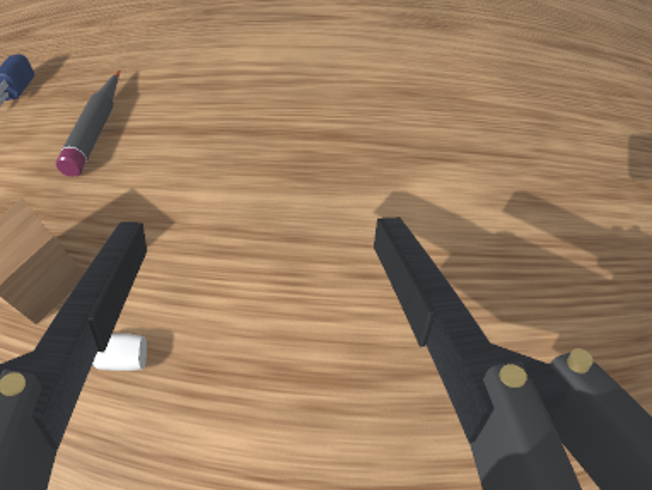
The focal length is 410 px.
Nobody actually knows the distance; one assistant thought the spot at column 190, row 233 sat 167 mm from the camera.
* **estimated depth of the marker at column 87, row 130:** 201 mm
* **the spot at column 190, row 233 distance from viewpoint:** 184 mm
